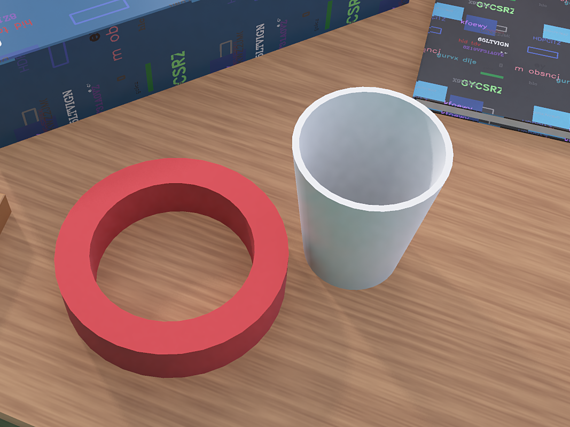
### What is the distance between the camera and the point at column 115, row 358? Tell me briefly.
Approximately 37.5 cm.

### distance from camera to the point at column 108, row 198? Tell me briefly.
Somewhere near 40.5 cm.

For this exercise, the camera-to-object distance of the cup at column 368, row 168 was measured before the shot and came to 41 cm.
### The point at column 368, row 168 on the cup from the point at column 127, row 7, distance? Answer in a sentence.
I get 14.8 cm.

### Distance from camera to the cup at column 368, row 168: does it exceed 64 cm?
No.

